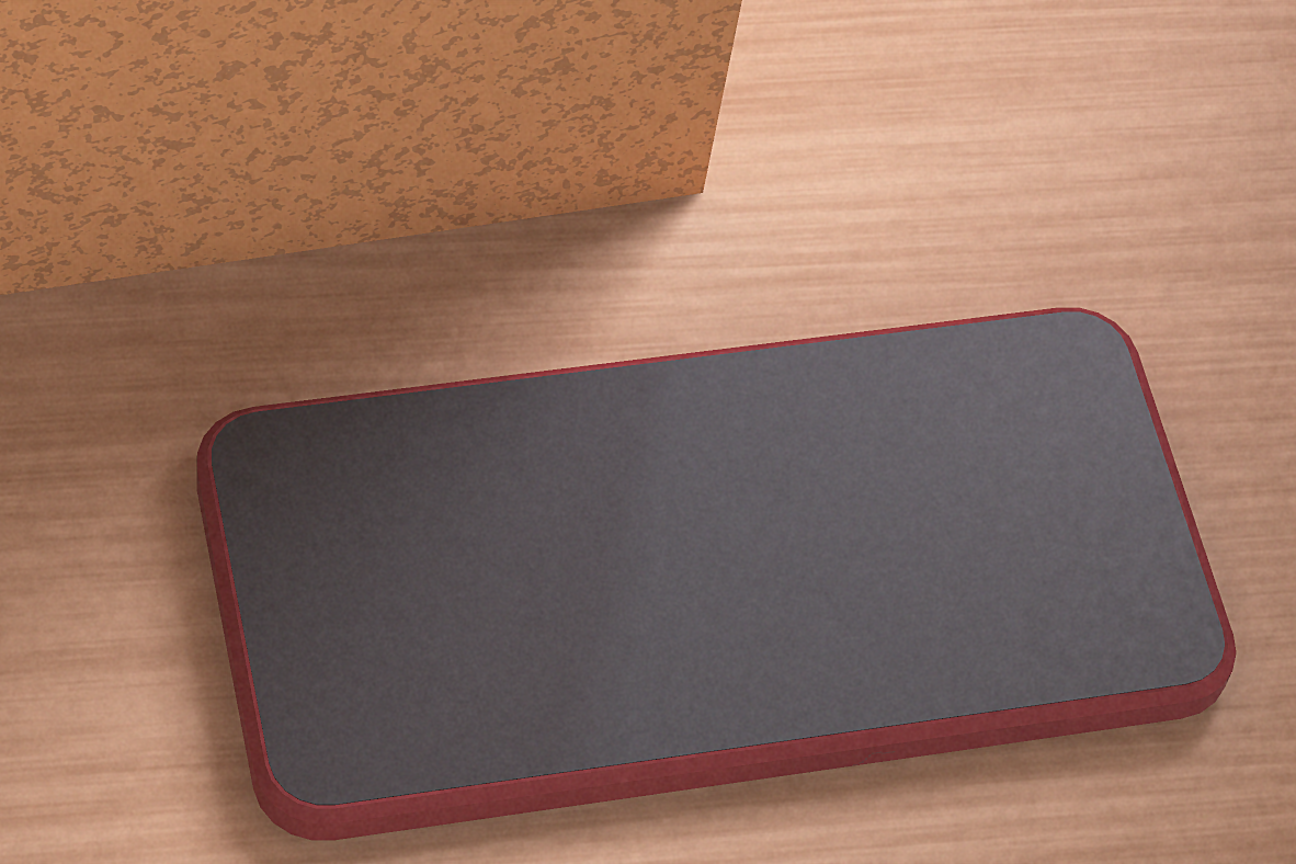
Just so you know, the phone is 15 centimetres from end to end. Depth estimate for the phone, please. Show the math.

Actual size = 15.0 cm (your figure)
Endpoints: (224, 633), (1185, 496)
Size in the image = √((1185 − 224)² + (633 − 496)²) = 971 px
Focal length ≈ 4100 px
Depth = focal length × actual size ÷ size in the image = 4100 × 15.0 ÷ 971 = 63.3 cm
